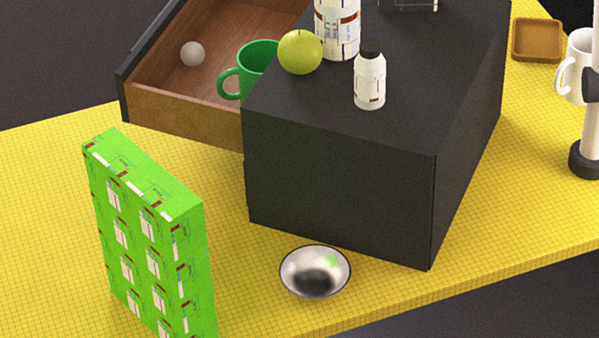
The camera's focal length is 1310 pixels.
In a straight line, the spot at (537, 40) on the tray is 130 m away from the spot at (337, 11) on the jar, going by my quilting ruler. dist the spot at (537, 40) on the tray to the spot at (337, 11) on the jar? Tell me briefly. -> It looks closer to 0.59 m, so I'd double-check that 130 m.
